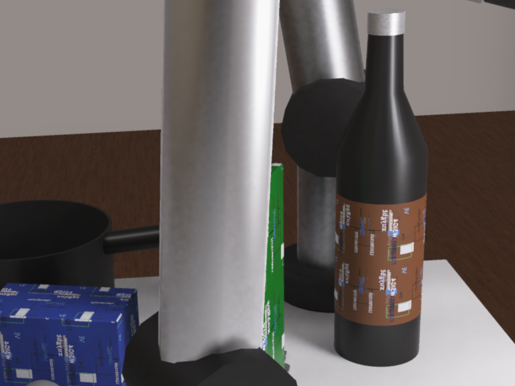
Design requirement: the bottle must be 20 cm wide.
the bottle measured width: 7.4 cm
